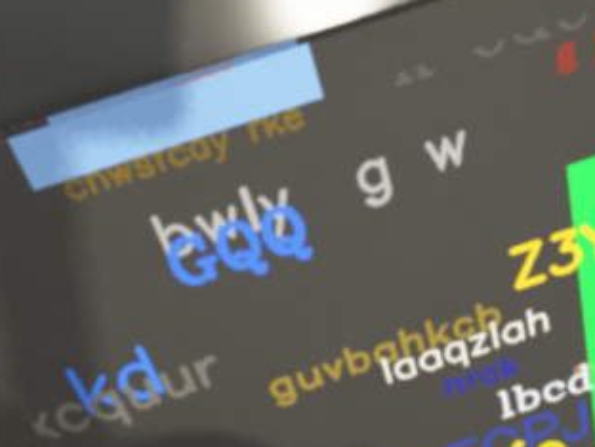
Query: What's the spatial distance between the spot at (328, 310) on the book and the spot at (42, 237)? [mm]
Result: about 57 mm
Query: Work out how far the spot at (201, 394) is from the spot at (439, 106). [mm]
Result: about 77 mm
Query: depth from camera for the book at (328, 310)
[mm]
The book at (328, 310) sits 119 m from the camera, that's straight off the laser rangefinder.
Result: I think there's been a mix-up: it looks like 119 mm, not 119 m.
